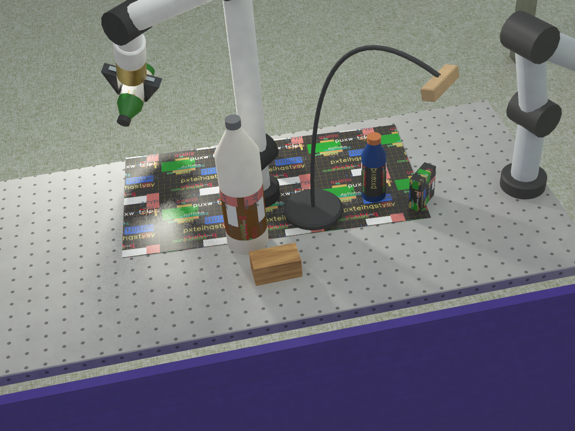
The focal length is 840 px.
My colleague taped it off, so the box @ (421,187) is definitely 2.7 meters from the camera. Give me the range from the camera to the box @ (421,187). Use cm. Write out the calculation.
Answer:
Distance ~ 270.0 cm (given)
There's nothing to calculate: the depth is 270.0 cm.
